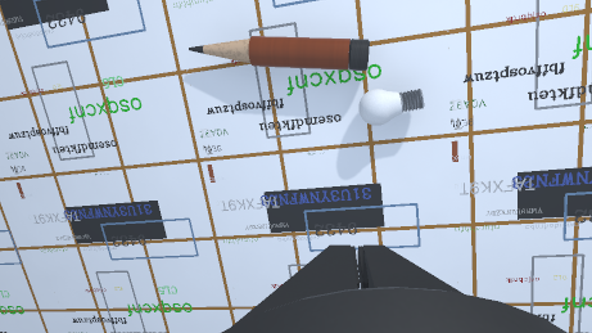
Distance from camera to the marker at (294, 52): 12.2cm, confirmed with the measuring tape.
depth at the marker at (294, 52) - 12.2cm
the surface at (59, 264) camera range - 19.6cm
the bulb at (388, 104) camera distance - 11.8cm
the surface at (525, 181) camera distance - 12.8cm
